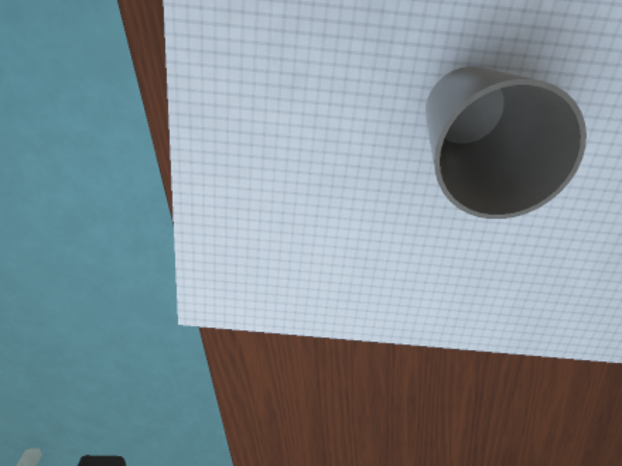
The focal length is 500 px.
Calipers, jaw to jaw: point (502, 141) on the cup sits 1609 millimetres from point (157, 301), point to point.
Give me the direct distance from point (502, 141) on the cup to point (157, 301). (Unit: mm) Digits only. 1609
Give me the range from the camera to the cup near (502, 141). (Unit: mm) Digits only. 461
